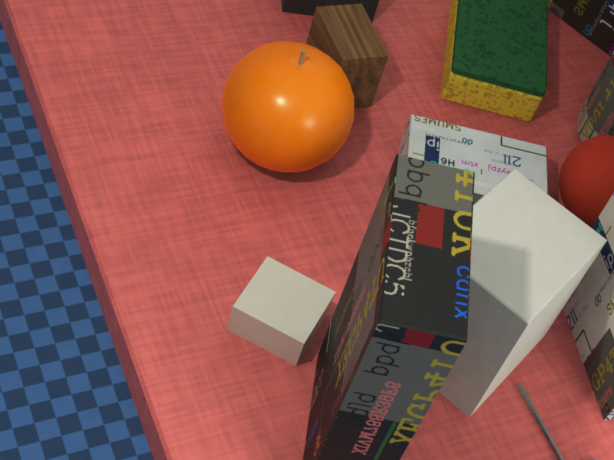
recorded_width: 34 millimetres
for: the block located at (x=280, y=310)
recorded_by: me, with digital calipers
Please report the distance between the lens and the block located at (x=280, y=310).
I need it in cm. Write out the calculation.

Real size ≈ 3.4 cm (from the question)
Endpoints: (243, 290), (317, 329)
Apparent size = √((317 − 243)² + (329 − 290)²) = 84 px
Focal length ≈ 1160 px
Depth = focal length × real size ÷ apparent size = 1160 × 3.4 ÷ 84 = 47.0 cm
